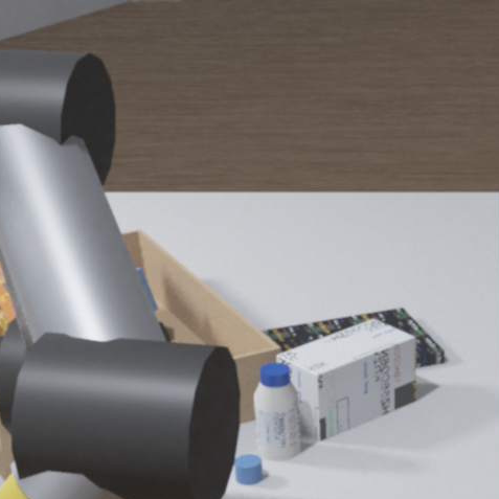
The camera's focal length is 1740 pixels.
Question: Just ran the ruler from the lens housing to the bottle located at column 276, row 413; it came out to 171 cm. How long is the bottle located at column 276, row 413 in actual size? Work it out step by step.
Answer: Distance from the camera = 171.0 cm (your figure)
Endpoints: (274, 363), (279, 460)
Span in pixels = √((279 - 274)² + (460 - 363)²) = 97 px
Physical span = distance from the camera · span in pixels / focal length = 171.0 · 97 / 1740 = 9.5 cm
